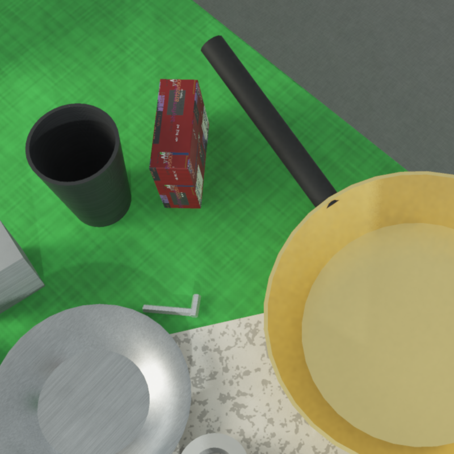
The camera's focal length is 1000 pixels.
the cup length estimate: 11cm
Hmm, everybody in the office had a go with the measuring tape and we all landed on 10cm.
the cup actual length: 10cm
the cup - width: 6cm
